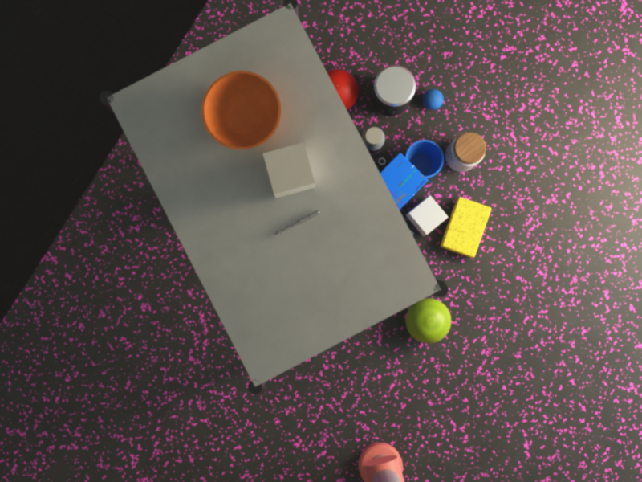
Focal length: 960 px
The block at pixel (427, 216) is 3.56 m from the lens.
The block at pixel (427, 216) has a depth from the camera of 3.56 m.
